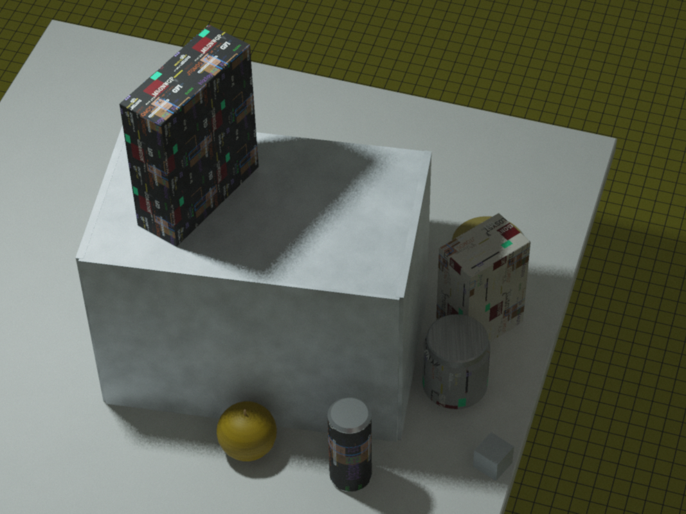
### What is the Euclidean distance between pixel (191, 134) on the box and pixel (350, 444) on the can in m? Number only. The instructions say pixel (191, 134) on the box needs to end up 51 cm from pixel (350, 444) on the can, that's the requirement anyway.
0.42

